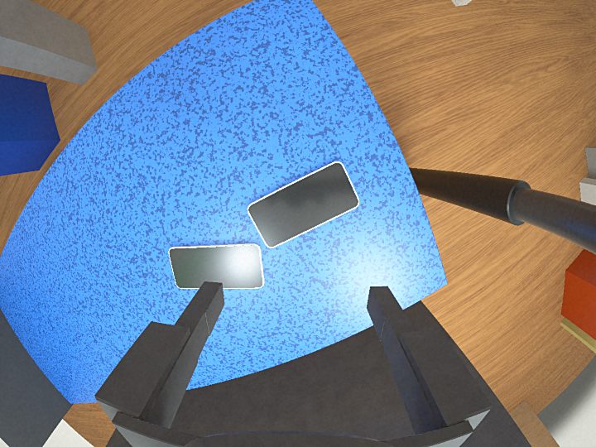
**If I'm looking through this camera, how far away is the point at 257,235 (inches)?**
15 inches from the camera.

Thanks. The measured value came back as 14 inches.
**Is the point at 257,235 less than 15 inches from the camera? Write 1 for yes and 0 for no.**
1

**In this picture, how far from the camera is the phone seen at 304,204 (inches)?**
That's 13 inches.

